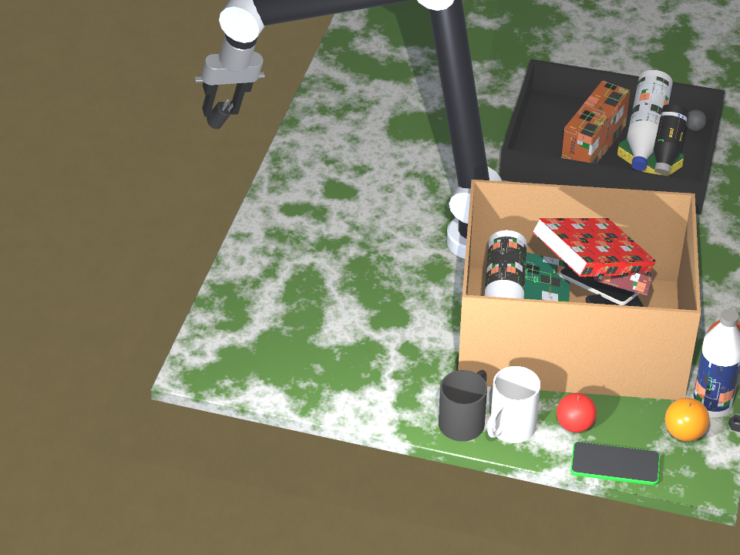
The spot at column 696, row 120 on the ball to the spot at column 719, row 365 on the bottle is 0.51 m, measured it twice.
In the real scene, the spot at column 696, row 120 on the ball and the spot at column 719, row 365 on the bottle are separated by 0.51 m, point to point.
